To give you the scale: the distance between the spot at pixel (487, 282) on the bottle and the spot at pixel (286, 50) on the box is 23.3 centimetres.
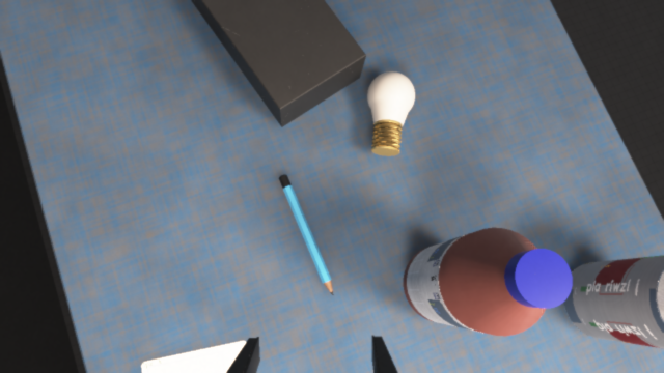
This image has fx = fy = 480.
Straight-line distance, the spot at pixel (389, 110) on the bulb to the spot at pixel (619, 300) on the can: 21 centimetres.
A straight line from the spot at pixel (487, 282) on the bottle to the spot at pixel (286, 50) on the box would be 23.3 centimetres long.
